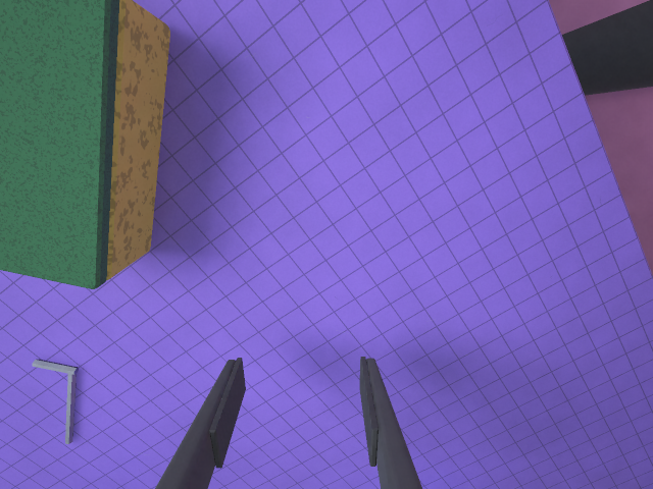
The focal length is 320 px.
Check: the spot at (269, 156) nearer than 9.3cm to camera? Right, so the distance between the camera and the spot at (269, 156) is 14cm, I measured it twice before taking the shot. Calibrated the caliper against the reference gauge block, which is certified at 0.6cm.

nope

